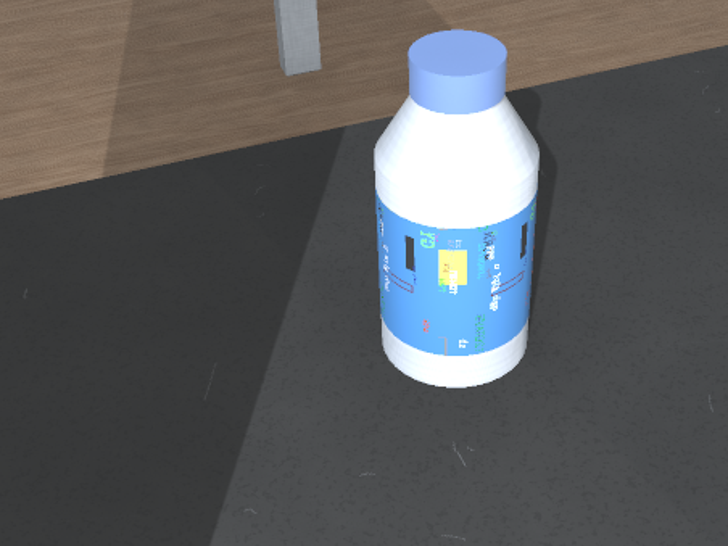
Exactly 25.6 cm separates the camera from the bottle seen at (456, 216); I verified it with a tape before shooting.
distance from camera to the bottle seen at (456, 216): 25.6 cm.
